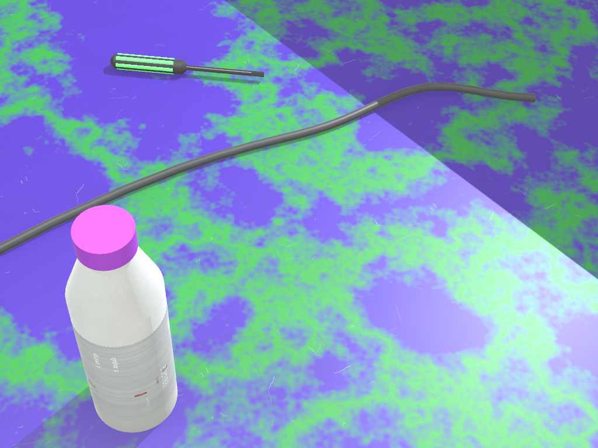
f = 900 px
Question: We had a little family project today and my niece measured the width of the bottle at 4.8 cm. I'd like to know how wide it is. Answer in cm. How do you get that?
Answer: Actual size = 4.8 cm, as given
No estimate is needed, so the answer is 4.8 cm.
